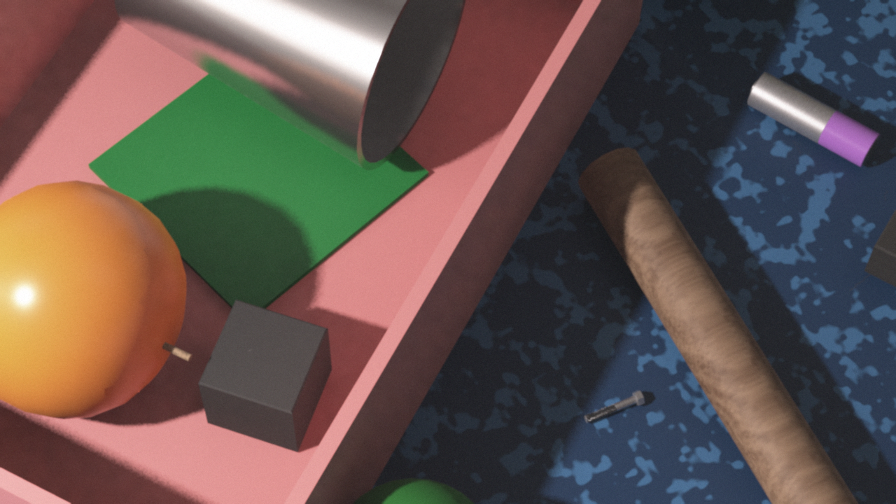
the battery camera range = 0.75 m
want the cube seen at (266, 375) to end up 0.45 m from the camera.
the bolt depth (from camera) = 0.7 m
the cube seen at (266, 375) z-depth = 0.67 m
